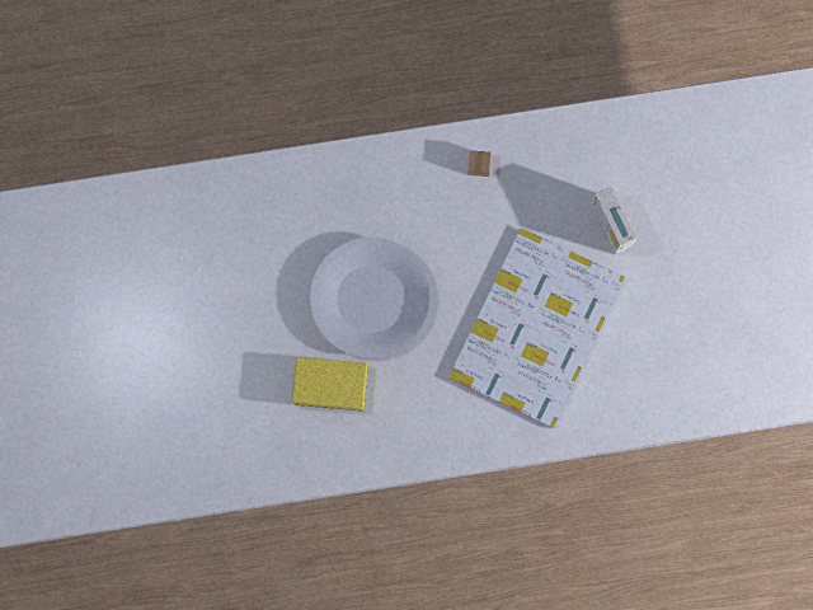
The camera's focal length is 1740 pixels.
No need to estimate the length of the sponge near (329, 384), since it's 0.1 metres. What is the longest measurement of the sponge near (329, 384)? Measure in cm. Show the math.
True size = 10.0 cm (given)
So the length is 10.0 cm.
